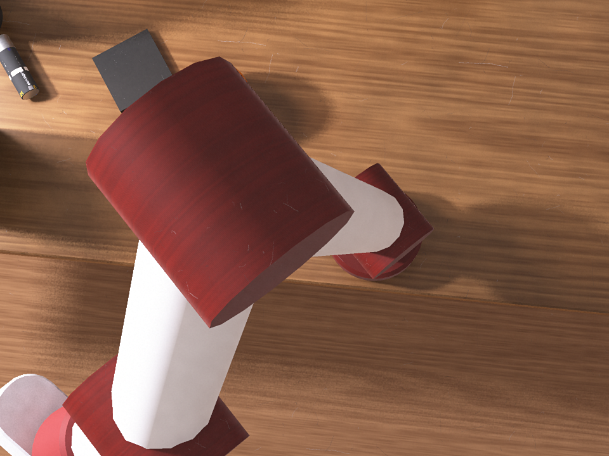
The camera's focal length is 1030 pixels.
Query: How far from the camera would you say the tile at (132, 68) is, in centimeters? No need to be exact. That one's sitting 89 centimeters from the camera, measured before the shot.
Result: 89 centimeters
